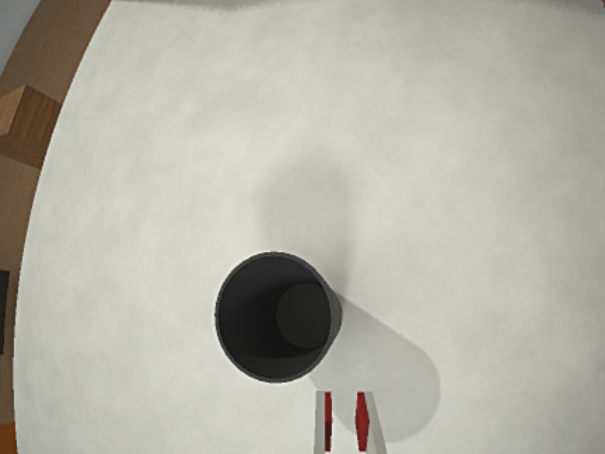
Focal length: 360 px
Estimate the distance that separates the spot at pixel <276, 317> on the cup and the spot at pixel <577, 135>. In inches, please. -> 13 inches
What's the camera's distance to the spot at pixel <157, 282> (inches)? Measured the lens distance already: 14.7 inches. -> 14.7 inches
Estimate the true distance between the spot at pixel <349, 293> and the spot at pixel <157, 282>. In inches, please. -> 8.3 inches
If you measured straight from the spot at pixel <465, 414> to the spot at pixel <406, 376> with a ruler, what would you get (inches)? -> 2.4 inches
